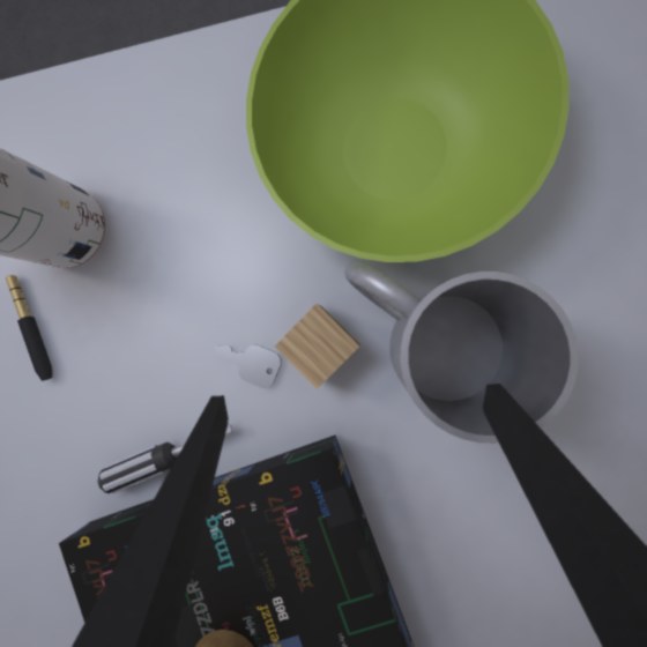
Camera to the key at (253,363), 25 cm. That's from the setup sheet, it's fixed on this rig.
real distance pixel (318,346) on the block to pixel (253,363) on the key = 5 cm.
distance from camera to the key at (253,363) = 25 cm.
